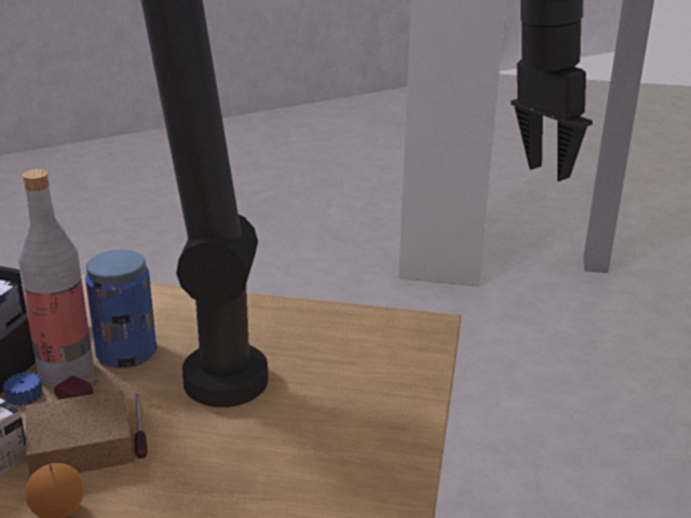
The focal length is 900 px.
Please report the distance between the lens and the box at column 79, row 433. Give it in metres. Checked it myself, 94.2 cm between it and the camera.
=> 0.942 m
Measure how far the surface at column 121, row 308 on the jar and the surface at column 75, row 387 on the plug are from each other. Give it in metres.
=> 0.106 m
